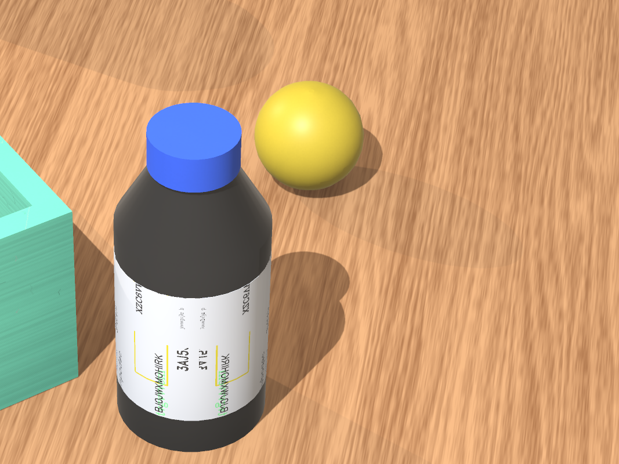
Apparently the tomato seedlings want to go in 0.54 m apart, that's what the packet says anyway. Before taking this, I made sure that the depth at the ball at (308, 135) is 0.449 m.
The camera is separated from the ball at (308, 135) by 0.449 m.
